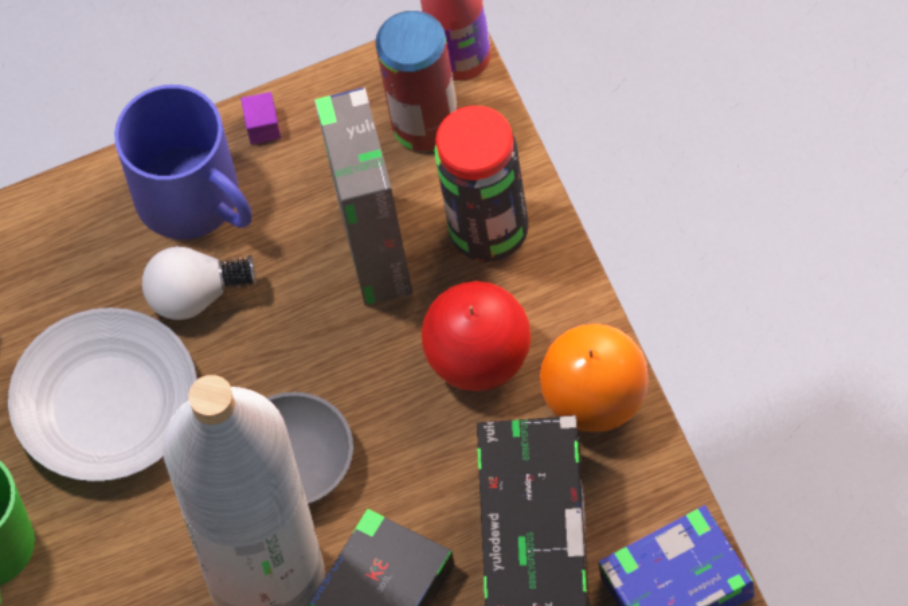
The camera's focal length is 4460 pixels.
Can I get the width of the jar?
6 cm
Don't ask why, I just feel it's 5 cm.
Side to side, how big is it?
6 cm
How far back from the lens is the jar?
330 cm
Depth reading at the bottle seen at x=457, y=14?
340 cm
